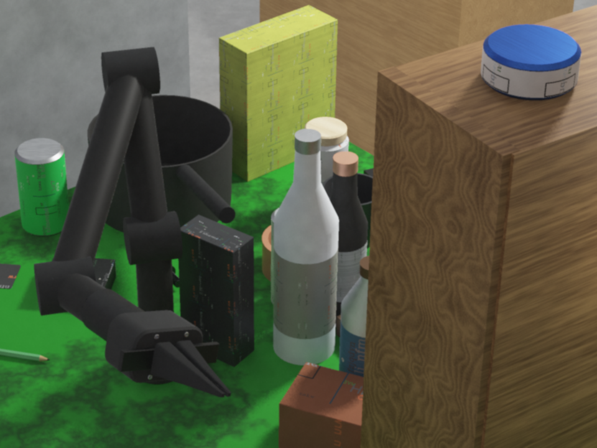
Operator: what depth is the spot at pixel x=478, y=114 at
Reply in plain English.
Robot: That's 131 centimetres.
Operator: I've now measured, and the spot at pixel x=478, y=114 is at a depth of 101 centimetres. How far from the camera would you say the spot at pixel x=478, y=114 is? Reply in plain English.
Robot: It's 101 centimetres, as stated.
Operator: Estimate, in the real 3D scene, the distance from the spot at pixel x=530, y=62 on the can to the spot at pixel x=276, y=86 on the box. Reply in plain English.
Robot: It comes to 69 centimetres.
